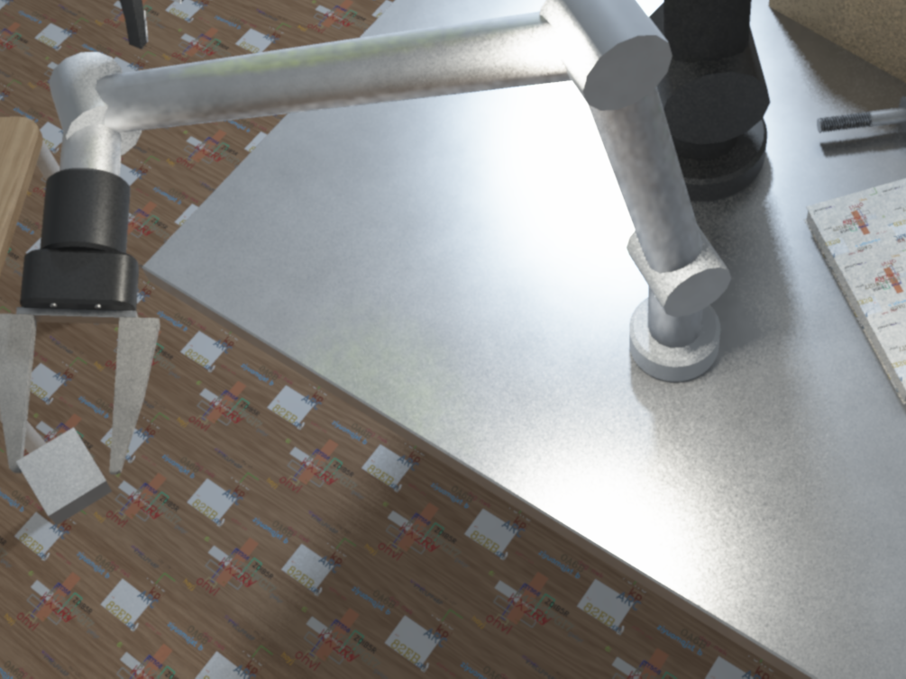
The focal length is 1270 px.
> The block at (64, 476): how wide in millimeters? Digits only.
48
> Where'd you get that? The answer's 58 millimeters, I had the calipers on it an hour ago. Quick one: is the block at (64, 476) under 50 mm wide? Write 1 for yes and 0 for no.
0
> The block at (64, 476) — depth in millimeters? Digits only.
1138
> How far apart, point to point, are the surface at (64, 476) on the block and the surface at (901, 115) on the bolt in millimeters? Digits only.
1051
